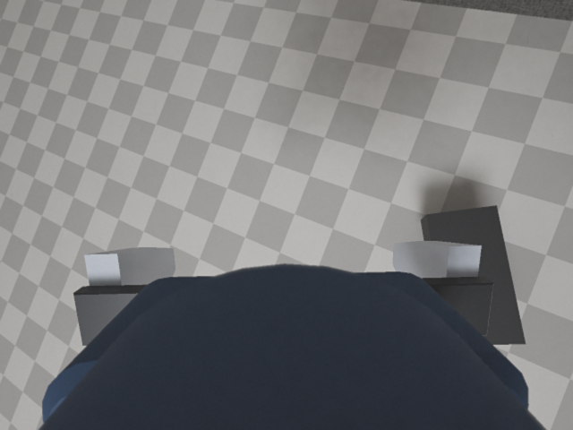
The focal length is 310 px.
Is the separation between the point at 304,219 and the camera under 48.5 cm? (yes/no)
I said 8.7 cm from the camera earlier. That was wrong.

yes

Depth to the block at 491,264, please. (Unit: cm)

21.9

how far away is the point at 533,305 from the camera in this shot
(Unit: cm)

24.3

